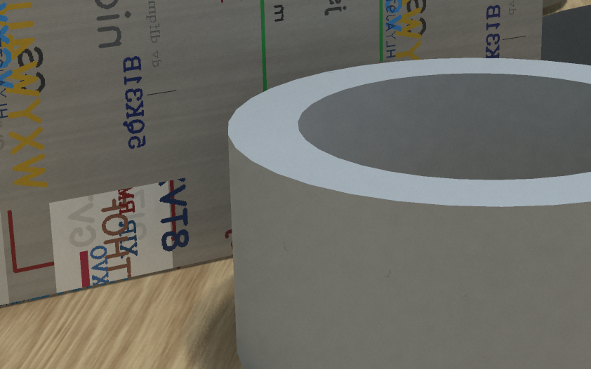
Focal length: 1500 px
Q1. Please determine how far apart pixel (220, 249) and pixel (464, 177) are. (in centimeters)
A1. 6.2 cm

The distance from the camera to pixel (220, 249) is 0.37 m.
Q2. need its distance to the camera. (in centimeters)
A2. 37 cm

